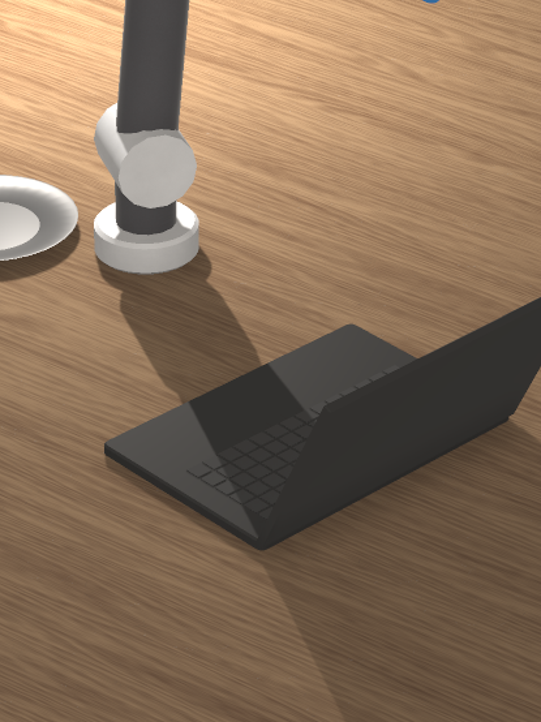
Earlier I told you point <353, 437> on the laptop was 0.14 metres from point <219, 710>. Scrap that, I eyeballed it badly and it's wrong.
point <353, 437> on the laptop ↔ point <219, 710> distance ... 0.27 metres
